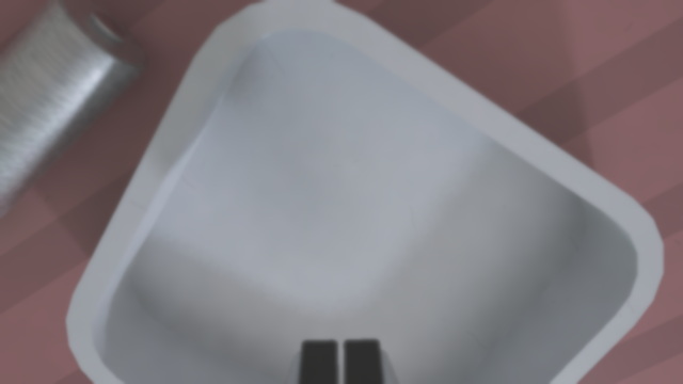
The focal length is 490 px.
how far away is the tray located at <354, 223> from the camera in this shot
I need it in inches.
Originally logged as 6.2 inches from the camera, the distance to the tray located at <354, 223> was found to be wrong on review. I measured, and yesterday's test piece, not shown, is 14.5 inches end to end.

around 4.9 inches

